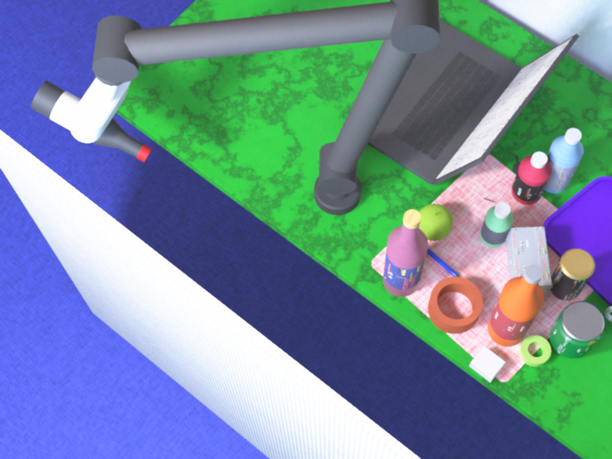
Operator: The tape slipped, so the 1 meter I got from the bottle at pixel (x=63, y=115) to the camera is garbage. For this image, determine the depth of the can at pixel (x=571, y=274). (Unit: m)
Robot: 1.9 meters.
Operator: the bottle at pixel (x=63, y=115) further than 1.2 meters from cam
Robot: yes
